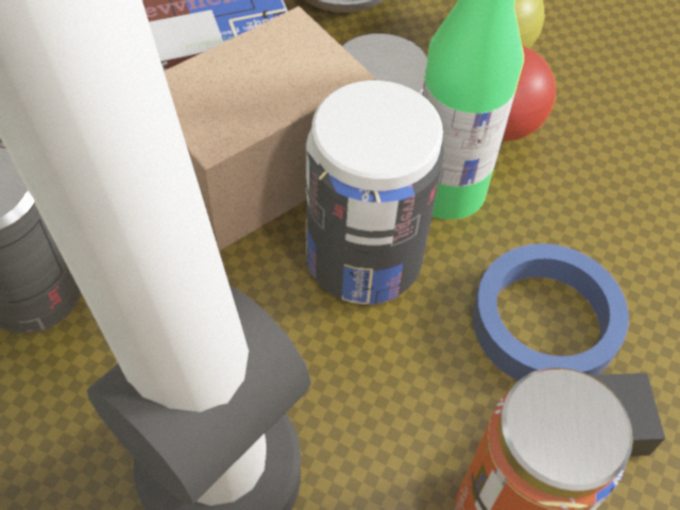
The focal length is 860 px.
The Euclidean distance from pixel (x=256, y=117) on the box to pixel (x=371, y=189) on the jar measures 0.118 m.
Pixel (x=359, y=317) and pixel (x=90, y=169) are 0.345 m apart.
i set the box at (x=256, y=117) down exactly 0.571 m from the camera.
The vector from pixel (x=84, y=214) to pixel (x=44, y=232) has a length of 0.25 m.
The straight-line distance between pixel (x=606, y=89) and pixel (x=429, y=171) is 0.29 m.
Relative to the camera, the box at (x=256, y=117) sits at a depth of 0.571 m.
